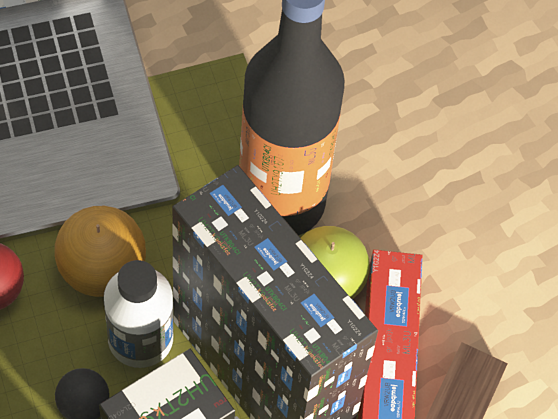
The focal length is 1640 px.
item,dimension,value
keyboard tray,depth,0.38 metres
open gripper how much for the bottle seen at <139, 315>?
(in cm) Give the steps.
Distance ≈ 126.3 cm
Edge pixels: (105, 315), (172, 312)
Apparent span = √((172 − 105)² + (315 − 312)²) = 67 px
Physical span = distance × apparent span ÷ focal length = 126.3 × 67 ÷ 1640 = 5.2 cm
